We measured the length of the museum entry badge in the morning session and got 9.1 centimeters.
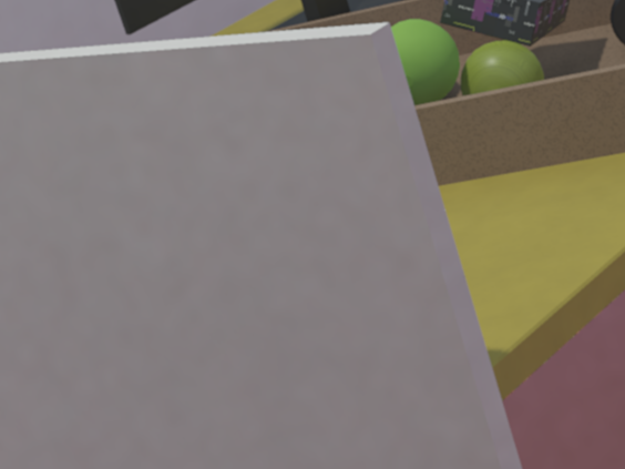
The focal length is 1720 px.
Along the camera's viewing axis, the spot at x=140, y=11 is 199.7 centimeters out.
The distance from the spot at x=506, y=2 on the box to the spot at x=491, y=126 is 16.5 centimeters.
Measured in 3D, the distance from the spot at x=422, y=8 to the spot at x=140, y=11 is 33.9 centimeters.
